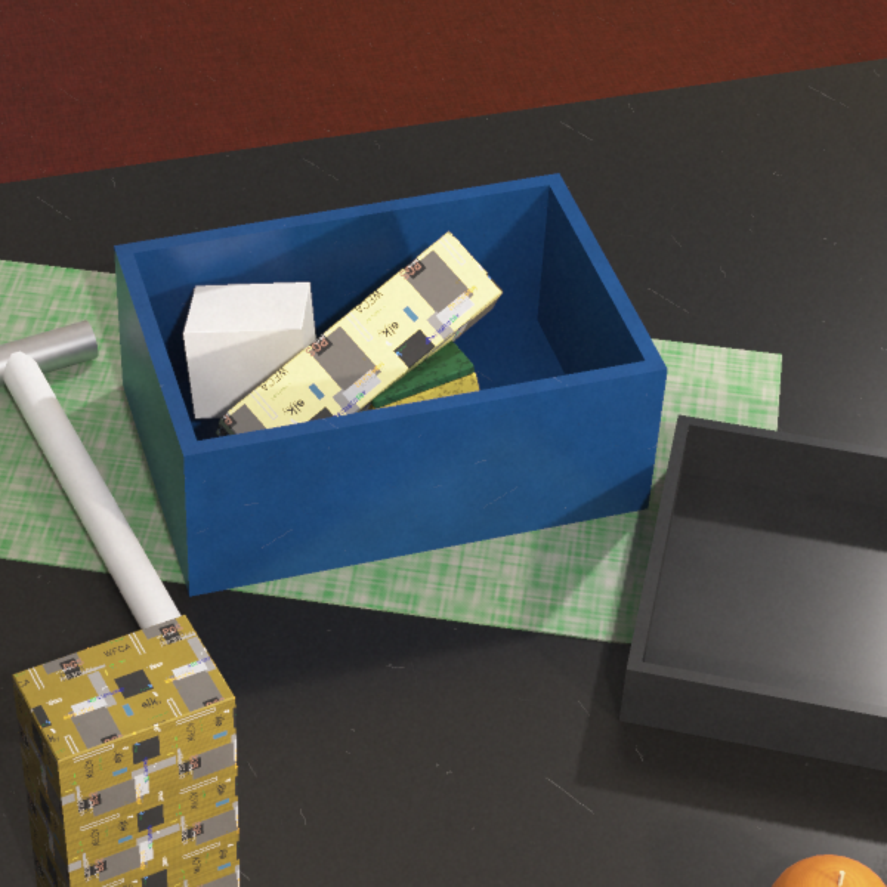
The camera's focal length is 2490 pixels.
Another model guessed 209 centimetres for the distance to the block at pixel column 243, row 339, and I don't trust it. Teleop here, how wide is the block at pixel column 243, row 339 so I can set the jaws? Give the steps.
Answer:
Depth ~ 156.3 cm
Endpoints: (187, 352), (305, 348)
Apparent size = sqrt((305 - 187)**2 + (352 - 348)**2) = 118 px
Real size = depth * apparent size / focal length = 156.3 * 118 / 2490 = 7.4 cm
